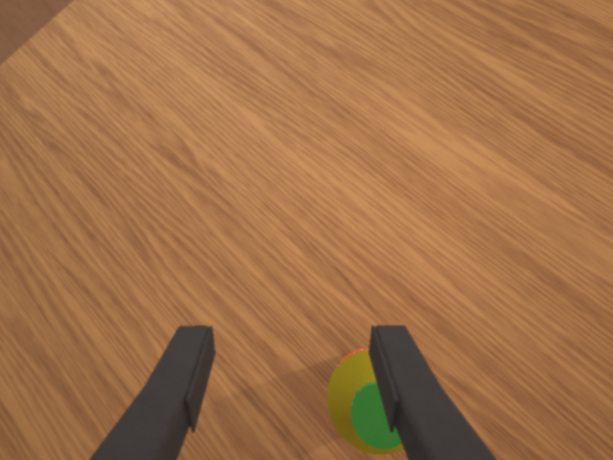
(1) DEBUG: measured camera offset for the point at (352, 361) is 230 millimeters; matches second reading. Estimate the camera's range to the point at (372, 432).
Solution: 178 millimeters.
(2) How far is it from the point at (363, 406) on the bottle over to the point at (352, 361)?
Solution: 48 millimeters.
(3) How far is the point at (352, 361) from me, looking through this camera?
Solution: 230 millimeters.
